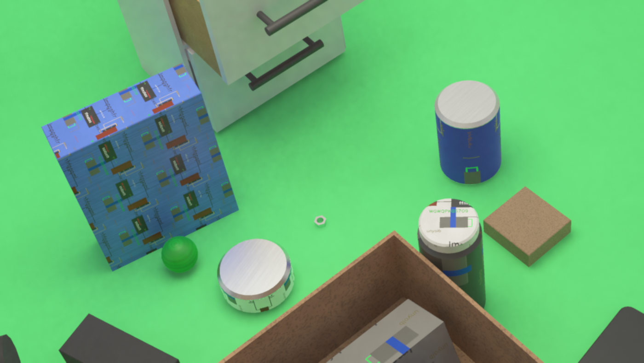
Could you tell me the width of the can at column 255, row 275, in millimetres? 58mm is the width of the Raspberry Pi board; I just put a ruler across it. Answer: 83mm
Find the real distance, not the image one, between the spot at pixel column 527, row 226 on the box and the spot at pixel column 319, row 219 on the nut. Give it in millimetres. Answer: 246mm
